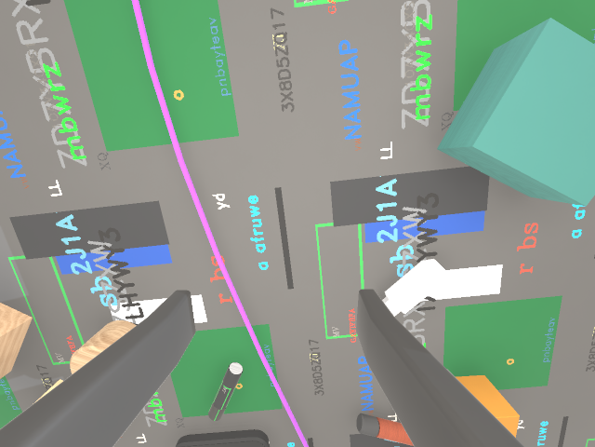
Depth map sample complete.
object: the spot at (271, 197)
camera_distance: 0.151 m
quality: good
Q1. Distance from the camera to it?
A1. 0.151 m

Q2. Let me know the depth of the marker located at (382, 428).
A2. Approx. 0.182 m

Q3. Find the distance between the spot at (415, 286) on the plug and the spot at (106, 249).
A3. Approx. 0.194 m

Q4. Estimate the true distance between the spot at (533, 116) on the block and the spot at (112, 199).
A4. Approx. 0.221 m

